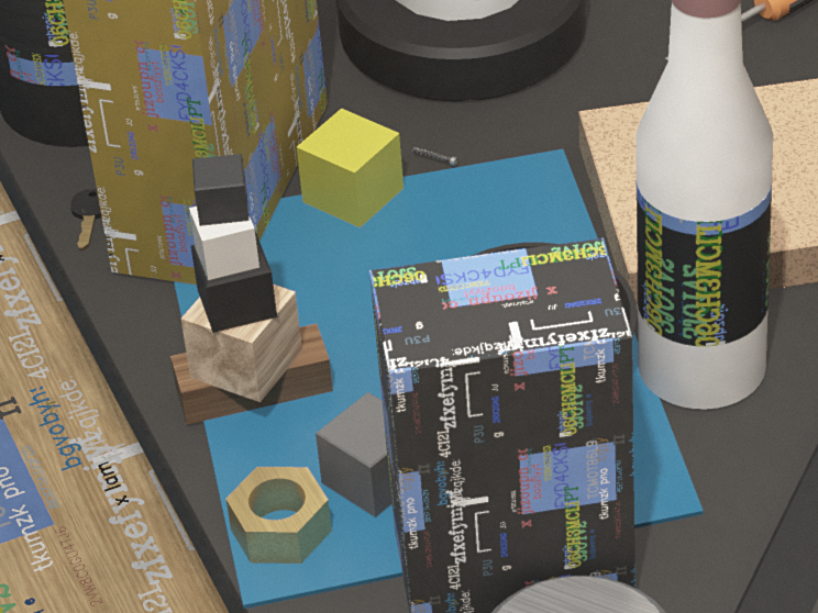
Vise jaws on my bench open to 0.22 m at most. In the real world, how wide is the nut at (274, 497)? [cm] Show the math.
Distance: about 121.3 cm
Endpoints: (229, 515), (329, 515)
Apparent size = 329 - 229 = 100 px
Focal length: about 2800 px
Physical size = distance * apparent size / focal length = 121.3 * 100 / 2800 = 4.3 cm
